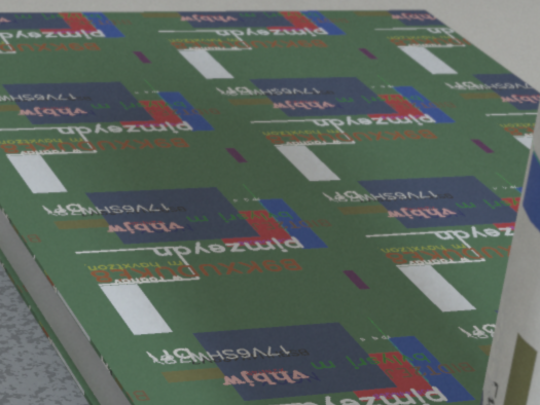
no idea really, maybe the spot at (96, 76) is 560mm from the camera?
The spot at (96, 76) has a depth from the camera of 502mm.
